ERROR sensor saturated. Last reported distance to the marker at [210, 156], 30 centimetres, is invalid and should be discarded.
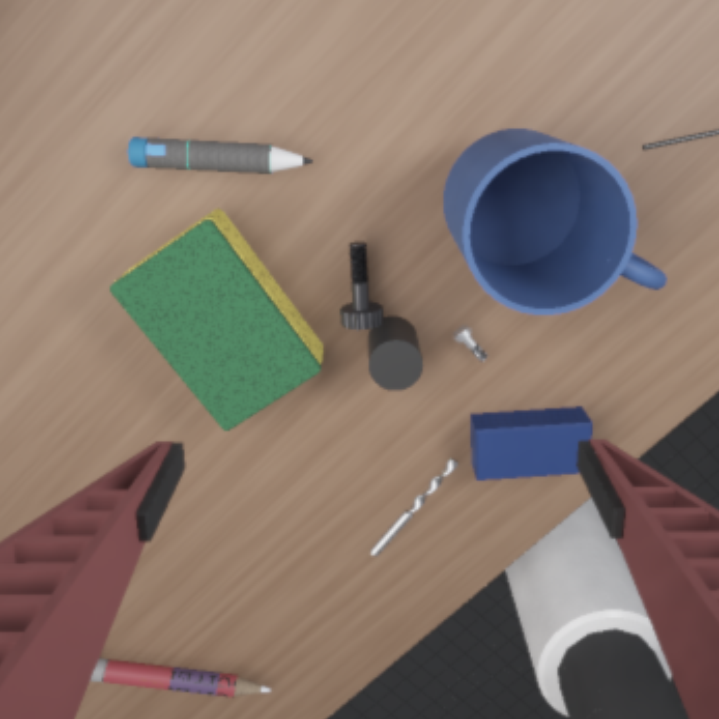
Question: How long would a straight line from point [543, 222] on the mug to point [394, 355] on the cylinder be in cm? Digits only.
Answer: 11.2

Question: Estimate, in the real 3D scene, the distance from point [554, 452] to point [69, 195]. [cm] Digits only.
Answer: 30.8

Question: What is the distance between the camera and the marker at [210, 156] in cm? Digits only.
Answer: 39.6

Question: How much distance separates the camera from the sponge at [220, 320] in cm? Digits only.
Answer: 40.7

